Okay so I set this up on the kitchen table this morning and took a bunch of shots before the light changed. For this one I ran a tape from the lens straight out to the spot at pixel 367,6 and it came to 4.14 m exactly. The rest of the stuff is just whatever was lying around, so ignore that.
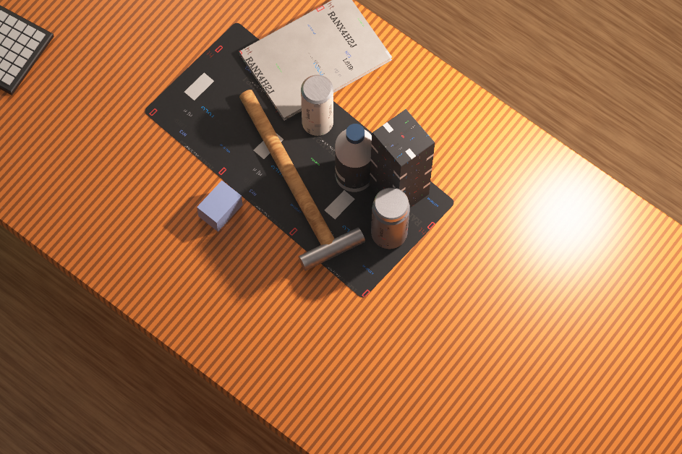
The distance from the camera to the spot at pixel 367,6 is 4.14 m.
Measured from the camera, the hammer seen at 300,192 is 3.26 m away.
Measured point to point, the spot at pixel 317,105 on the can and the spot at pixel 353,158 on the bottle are 0.11 m apart.
